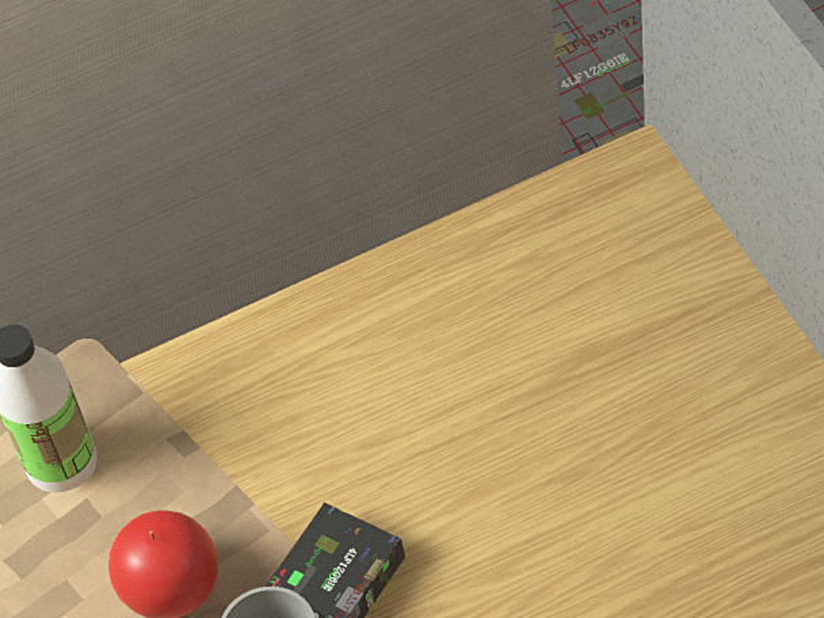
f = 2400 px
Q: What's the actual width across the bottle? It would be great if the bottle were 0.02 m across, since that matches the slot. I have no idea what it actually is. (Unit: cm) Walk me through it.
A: Distance from the camera ~ 182.2 cm
Opposite edges: (5, 422), (73, 392)
Apparent span = sqrt((73 - 5)**2 + (422 - 392)**2) = 74 px
True span = distance from the camera * apparent span / focal length = 182.2 * 74 / 2400 = 5.6 cm
